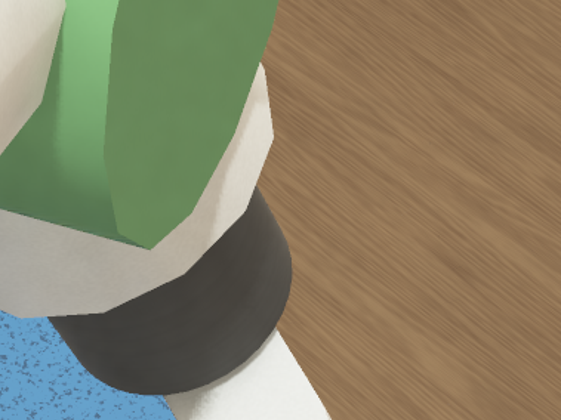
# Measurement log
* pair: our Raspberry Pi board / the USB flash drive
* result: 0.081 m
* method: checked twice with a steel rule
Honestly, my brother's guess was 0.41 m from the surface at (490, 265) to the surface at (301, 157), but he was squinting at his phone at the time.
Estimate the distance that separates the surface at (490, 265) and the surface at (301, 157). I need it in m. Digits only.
0.198

